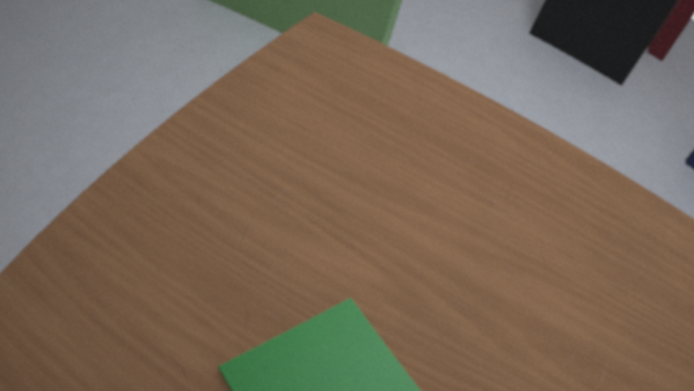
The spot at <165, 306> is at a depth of 0.229 m.
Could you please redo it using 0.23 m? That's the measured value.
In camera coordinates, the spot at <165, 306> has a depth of 0.23 m.
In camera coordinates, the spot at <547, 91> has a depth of 2.122 m.
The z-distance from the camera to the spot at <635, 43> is 2.159 m.
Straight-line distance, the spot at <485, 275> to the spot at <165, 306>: 0.171 m.
